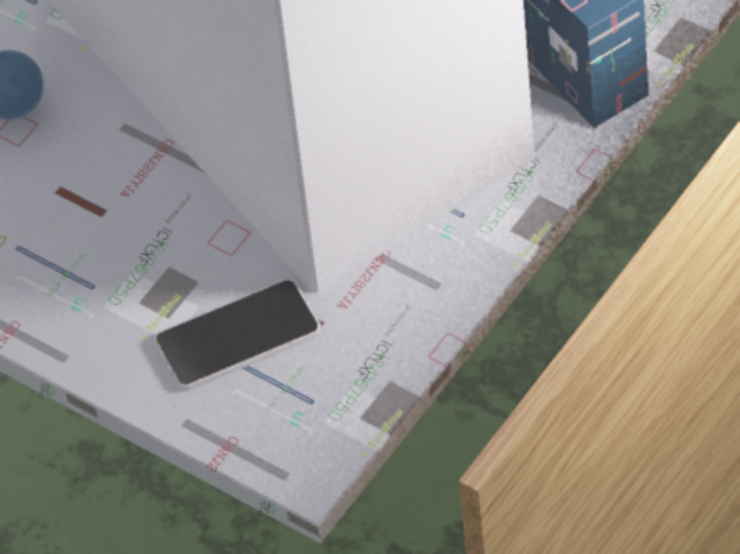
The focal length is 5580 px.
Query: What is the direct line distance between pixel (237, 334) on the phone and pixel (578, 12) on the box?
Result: 0.43 m
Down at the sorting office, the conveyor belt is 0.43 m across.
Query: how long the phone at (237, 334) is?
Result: 0.14 m
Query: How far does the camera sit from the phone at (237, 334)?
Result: 5.1 m
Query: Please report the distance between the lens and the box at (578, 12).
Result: 5.11 m
